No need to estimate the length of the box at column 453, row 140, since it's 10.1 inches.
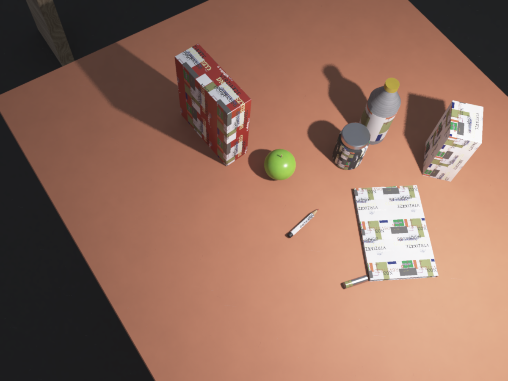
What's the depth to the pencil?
~64 inches
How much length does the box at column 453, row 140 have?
10.1 inches
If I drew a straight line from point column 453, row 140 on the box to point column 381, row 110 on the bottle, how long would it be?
~8.6 inches
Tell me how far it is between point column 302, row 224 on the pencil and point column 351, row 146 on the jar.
~10.5 inches
